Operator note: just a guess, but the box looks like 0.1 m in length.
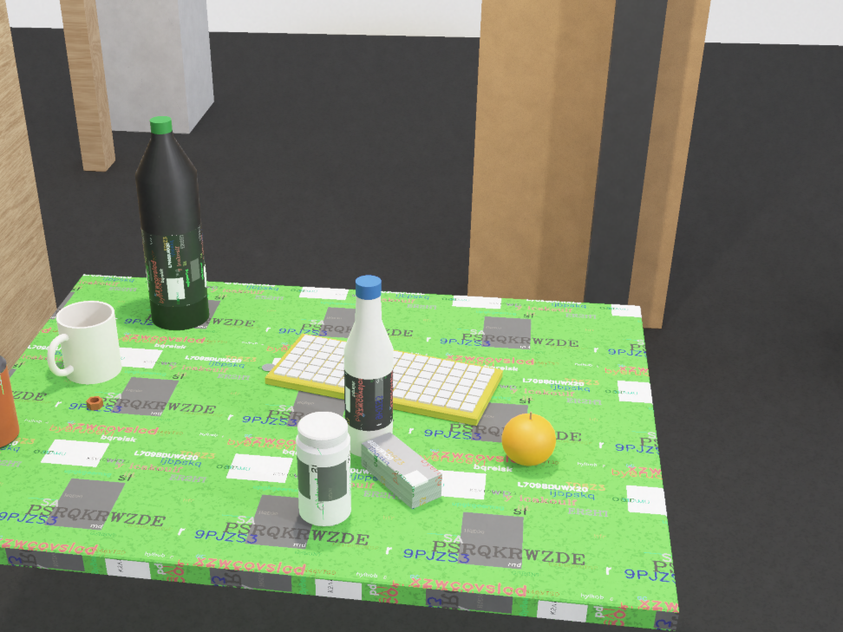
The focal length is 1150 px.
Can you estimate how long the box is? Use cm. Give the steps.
Distance from the camera ≈ 138.1 cm
Edge pixels: (367, 440), (435, 498)
Size in the image = √((435 − 367)² + (498 − 440)²) = 89 px
Real size = distance from the camera × size in the image / focal length = 138.1 × 89 / 1150 = 10.7 cm
